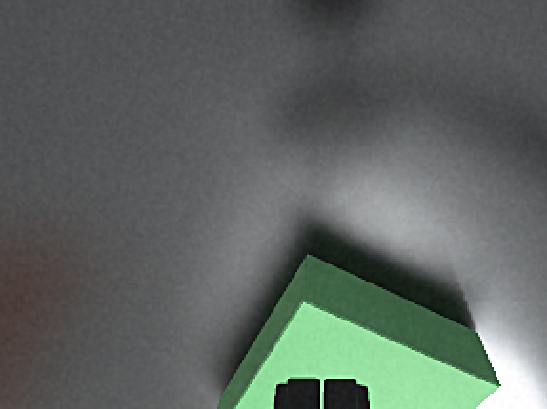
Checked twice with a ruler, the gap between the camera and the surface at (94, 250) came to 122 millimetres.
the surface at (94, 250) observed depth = 122 millimetres
